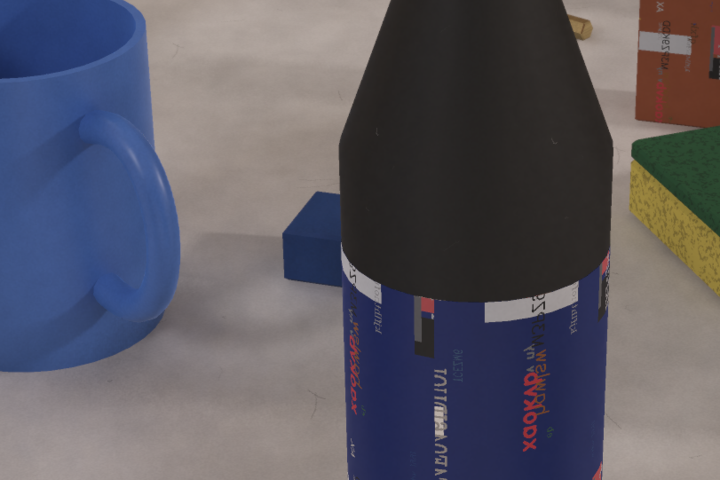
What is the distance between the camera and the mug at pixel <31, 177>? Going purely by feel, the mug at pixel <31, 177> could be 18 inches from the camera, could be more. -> It's roughly 24.8 inches from the lens.
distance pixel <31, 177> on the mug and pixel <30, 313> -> My estimate is 1.8 inches.
